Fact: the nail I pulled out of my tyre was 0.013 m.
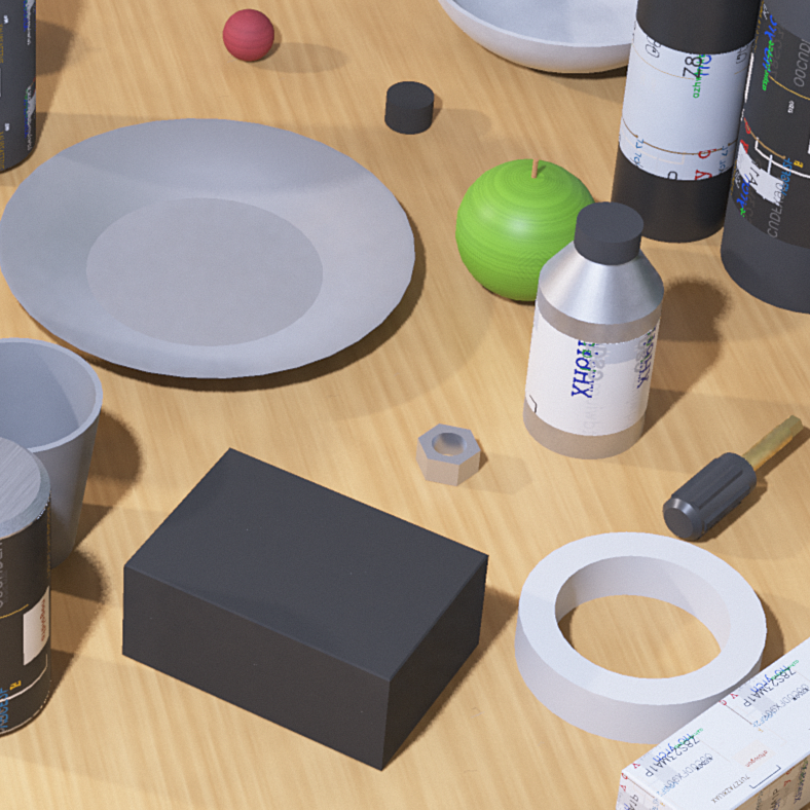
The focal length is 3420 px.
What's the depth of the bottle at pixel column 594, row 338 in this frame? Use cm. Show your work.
True span ≈ 5.6 cm
Edges: (534, 321), (656, 339)
Span in pixels = √((656 − 534)² + (339 − 321)²) = 123 px
Depth = focal length × true span ÷ span in pixels = 3420 × 5.6 ÷ 123 = 155.7 cm
